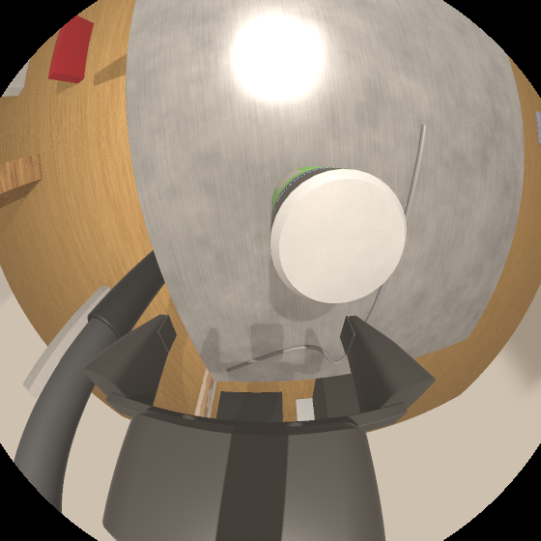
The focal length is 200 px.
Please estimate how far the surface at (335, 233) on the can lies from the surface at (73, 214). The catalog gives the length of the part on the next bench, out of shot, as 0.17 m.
1.473 m

